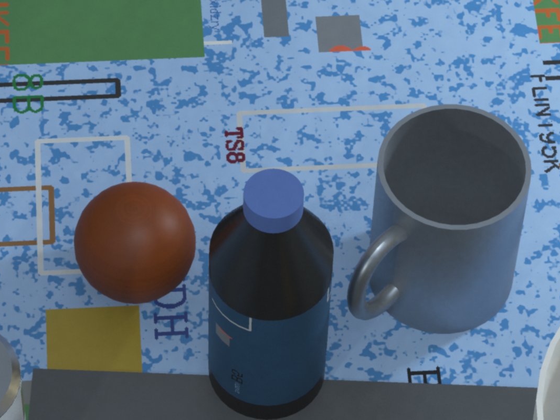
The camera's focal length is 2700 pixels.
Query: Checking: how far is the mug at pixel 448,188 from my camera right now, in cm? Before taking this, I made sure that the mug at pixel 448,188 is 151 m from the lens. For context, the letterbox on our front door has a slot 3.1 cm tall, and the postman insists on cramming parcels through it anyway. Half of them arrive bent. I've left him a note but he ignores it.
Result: That 151 m doesn't fit this picture. I'd estimate 151 cm.
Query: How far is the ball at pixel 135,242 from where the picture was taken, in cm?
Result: 144 cm
